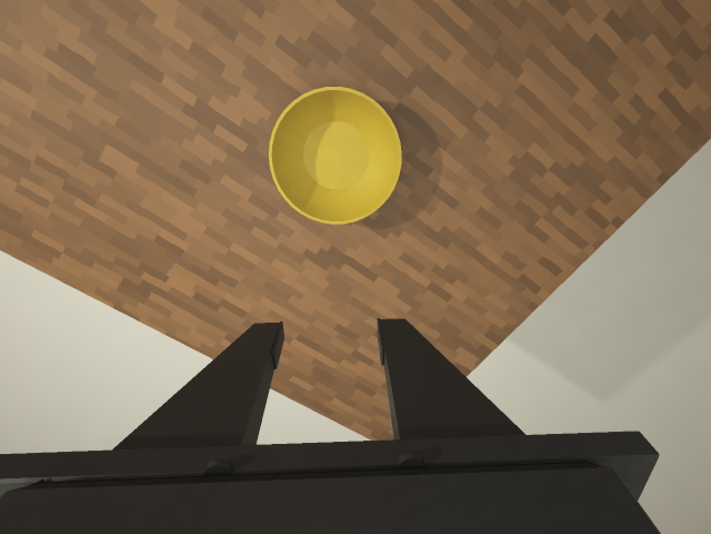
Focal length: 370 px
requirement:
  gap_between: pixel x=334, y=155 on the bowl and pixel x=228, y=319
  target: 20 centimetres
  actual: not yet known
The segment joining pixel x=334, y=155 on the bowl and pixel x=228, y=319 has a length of 25 centimetres.
